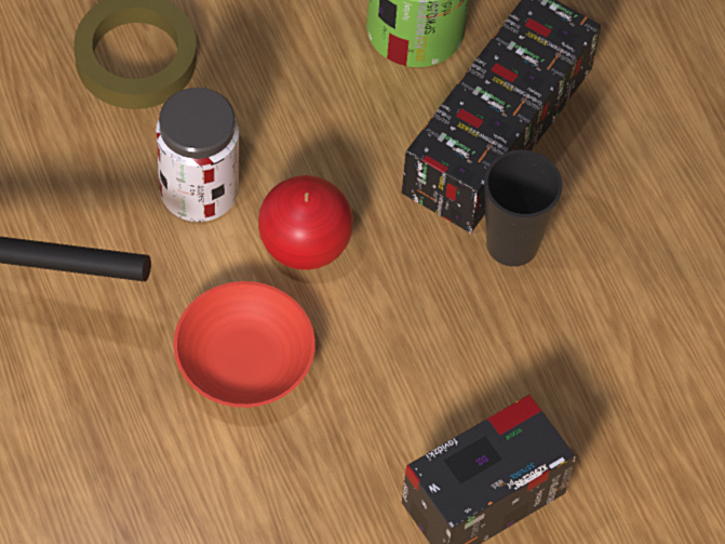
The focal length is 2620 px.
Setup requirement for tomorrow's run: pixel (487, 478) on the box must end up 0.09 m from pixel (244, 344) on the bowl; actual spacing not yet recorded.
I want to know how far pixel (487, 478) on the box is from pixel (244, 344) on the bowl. Straight line: 0.26 m.
